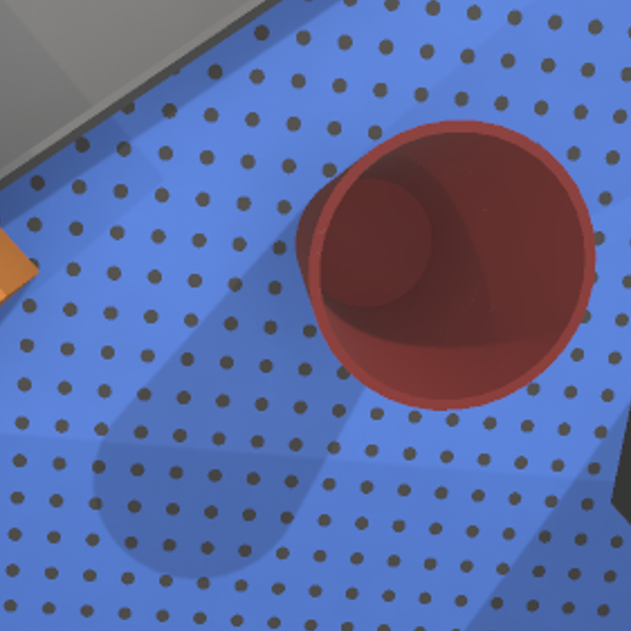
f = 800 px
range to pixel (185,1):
0.28 m.
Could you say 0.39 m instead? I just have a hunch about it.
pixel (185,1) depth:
0.28 m.
